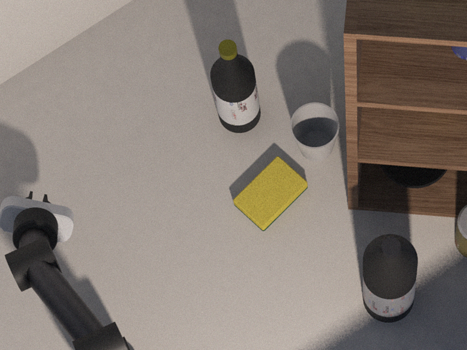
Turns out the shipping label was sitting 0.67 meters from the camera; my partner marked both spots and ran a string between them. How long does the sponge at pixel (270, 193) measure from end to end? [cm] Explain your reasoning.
Distance ≈ 310.8 cm
Edge pixels: (247, 216), (294, 170)
Size in pixels = sqrt((294 - 247)^2 + (216 - 170)^2) = 66 px
Focal length ≈ 1780 px
True size = distance * size in pixels / focal length = 310.8 * 66 / 1780 = 11.5 cm
